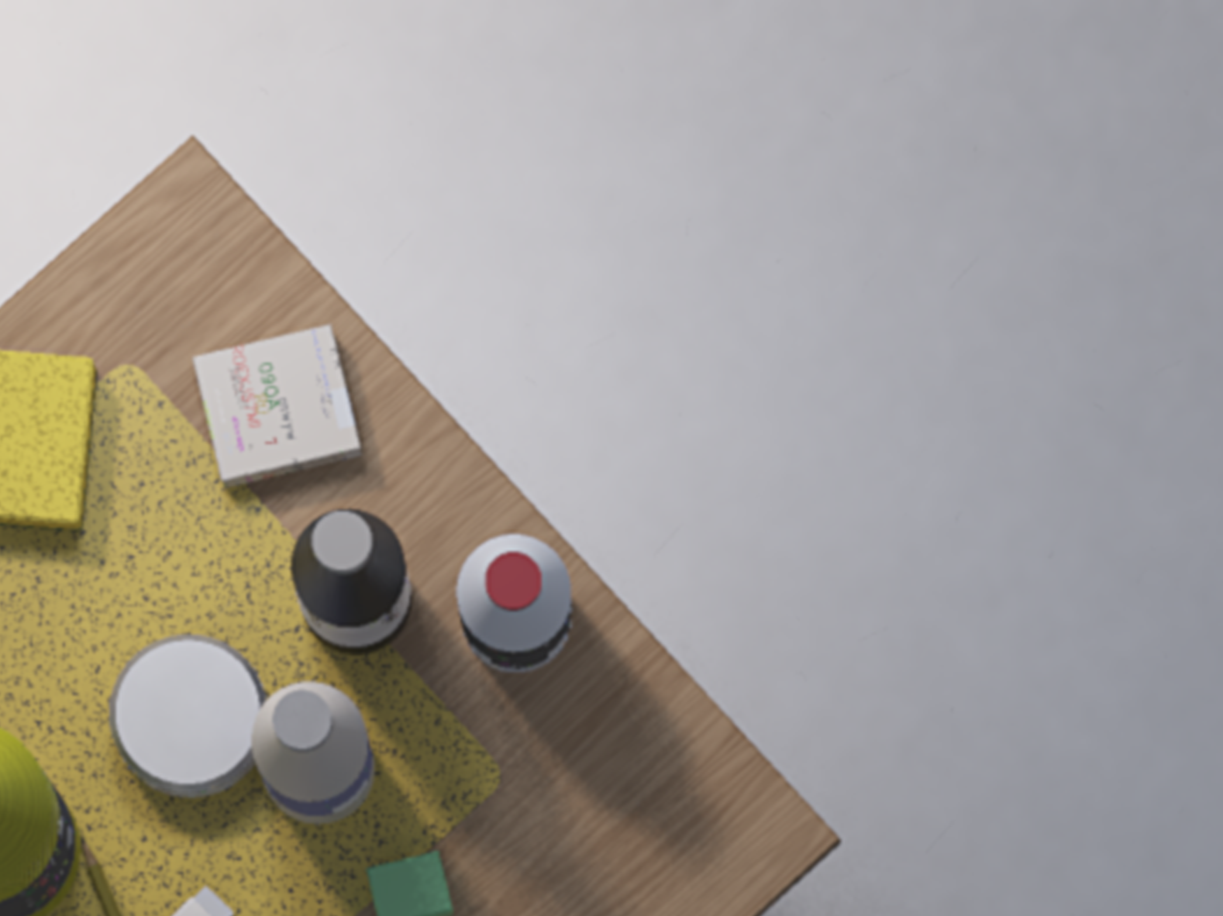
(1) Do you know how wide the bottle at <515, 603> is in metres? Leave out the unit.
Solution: 0.06
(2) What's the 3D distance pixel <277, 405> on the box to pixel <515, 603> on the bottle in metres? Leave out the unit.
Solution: 0.22
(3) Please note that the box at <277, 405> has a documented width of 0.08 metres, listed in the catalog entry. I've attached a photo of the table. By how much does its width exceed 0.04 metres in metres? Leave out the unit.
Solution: 0.04
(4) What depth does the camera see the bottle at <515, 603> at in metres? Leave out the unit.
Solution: 3.84
